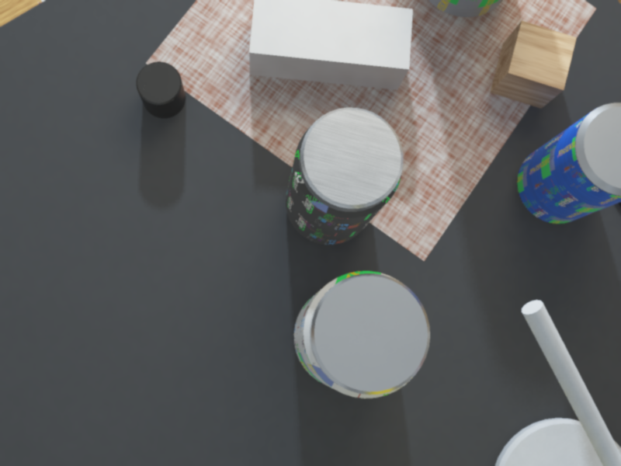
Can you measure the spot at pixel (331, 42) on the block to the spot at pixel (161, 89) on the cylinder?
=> 0.137 m
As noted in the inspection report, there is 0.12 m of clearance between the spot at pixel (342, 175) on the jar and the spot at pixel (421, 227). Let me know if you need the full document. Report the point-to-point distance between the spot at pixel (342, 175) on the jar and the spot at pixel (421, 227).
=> 0.12 m
